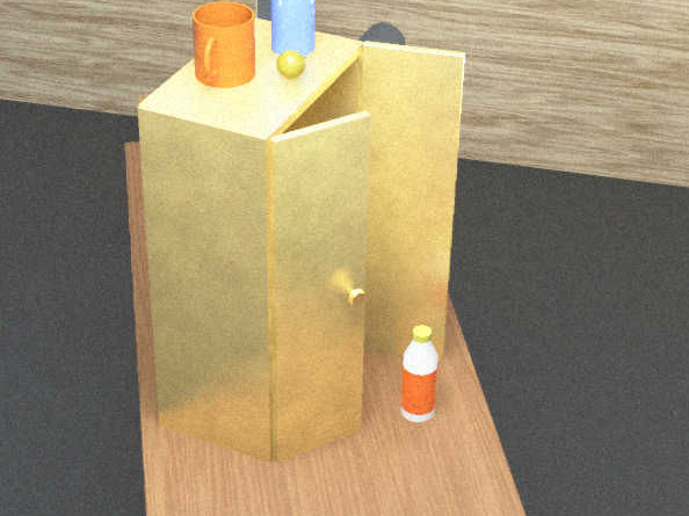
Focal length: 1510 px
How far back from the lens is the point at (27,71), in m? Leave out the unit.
5.27
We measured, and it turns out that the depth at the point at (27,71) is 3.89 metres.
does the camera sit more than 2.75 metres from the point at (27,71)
Yep
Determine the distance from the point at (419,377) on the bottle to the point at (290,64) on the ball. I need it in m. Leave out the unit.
0.43
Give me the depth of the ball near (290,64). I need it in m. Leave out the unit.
1.63
